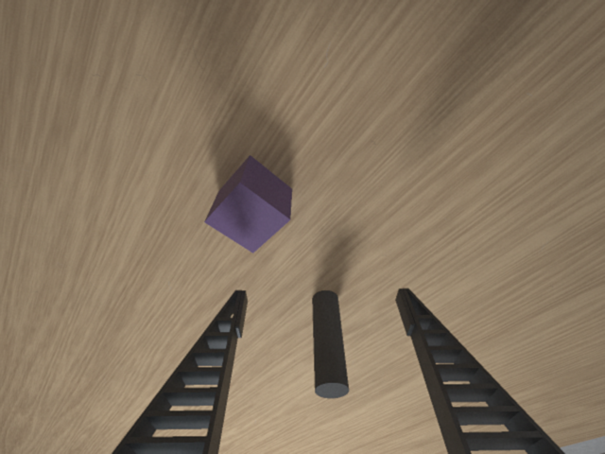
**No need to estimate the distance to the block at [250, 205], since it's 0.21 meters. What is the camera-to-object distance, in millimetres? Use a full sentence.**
Measured from the camera, the block at [250, 205] is 210 millimeters away.

